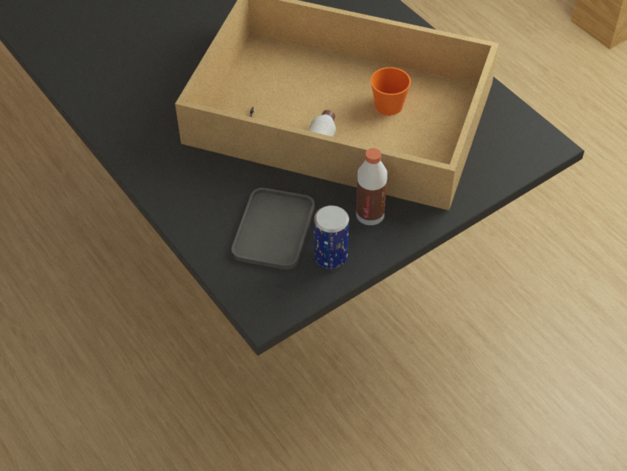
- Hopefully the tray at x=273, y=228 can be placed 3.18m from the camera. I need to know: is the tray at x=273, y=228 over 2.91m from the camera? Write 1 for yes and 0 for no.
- 0
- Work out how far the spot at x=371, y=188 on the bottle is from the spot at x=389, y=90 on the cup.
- 0.39m
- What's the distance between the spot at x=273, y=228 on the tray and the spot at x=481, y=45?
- 0.63m
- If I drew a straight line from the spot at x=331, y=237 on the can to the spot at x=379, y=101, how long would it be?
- 0.45m
